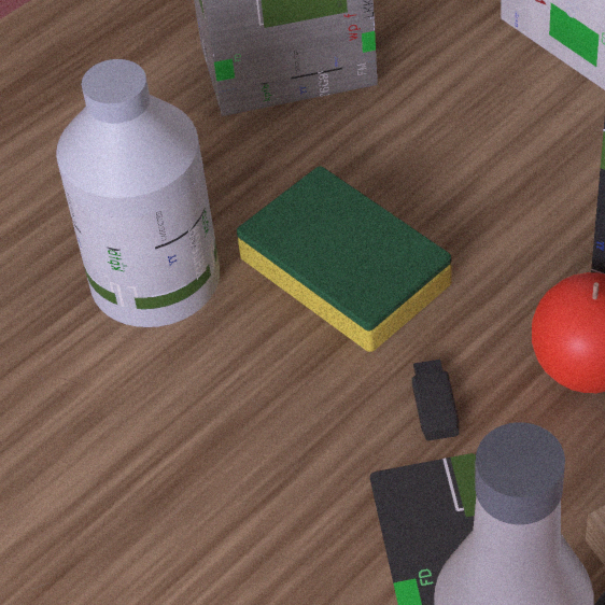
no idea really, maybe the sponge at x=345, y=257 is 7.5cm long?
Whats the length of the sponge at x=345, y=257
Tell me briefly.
close to 10.1cm
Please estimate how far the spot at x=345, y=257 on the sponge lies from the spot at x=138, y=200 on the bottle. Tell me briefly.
It's about 12.1cm.
